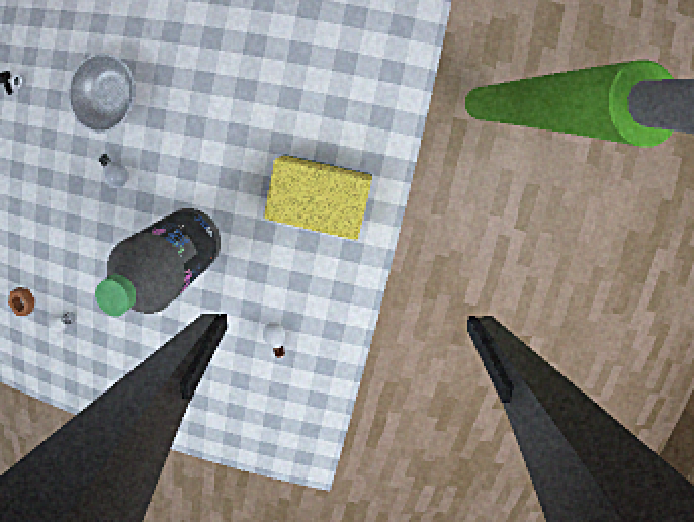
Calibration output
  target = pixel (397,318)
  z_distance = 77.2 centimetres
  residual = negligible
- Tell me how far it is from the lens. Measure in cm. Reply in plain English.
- The camera is separated from pixel (397,318) by 77.2 centimetres.
